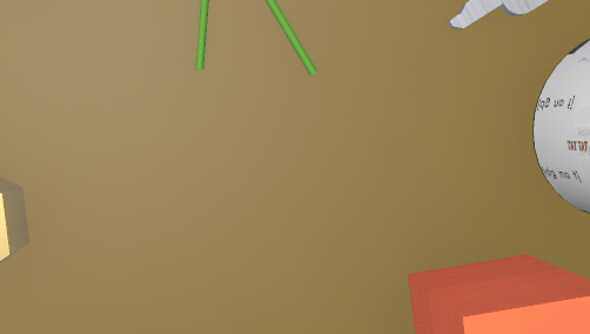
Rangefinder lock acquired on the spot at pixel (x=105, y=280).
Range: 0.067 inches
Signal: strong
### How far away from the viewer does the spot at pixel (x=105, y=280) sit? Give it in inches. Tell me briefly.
It looks closer to 7.9 inches, so I'd double-check that 0.067 inches.

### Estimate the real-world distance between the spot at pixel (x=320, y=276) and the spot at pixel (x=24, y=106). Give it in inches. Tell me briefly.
I get 5.3 inches.

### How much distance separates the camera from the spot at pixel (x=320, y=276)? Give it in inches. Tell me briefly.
Approximately 8.4 inches.

